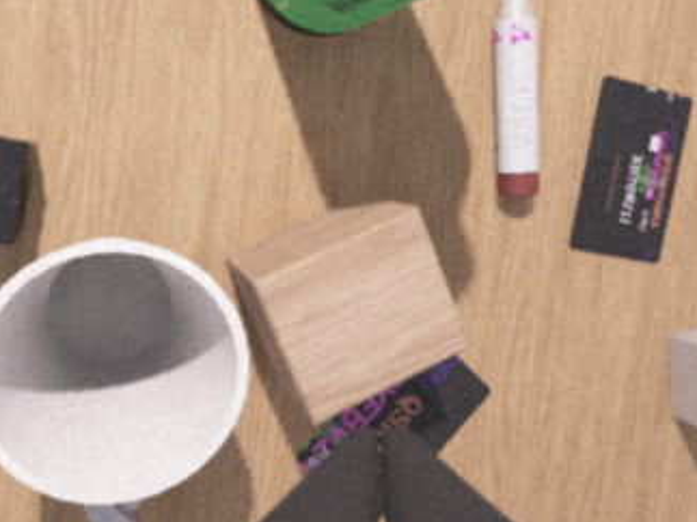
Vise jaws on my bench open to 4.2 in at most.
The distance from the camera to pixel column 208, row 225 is 13.8 in.
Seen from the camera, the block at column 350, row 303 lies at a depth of 11.8 in.
